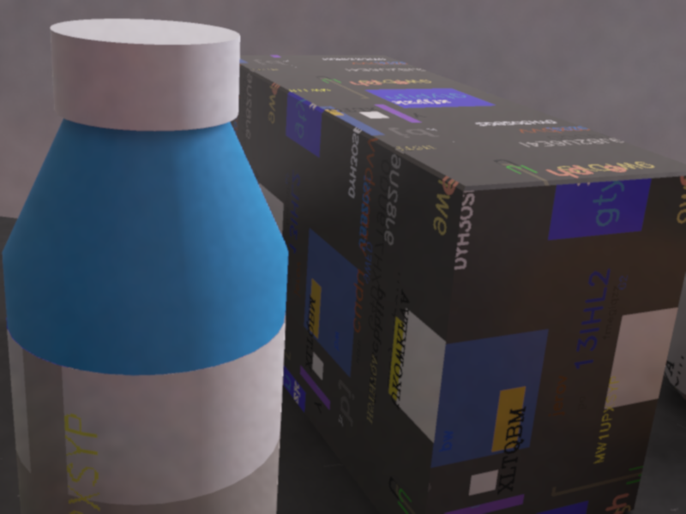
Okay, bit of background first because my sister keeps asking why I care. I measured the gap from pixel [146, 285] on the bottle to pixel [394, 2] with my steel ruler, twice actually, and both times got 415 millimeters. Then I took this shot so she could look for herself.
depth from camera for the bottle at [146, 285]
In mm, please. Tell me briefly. It's 137 millimeters away.
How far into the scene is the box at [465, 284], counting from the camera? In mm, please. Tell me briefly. The depth is 187 millimeters.
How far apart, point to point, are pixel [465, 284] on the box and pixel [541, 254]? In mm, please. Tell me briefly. It comes to 19 millimeters.
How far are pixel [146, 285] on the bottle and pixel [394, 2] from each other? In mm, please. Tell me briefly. Straight line: 415 millimeters.
